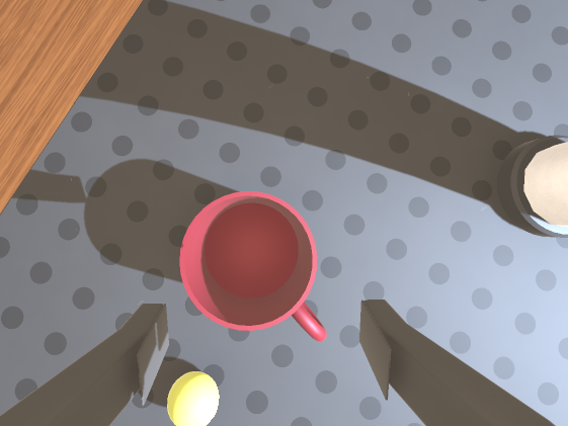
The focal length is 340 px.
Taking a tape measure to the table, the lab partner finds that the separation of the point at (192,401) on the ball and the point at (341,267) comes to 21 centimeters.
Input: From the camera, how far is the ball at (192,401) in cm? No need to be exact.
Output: about 34 centimeters
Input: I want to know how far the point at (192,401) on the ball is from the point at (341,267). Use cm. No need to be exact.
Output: 21 centimeters
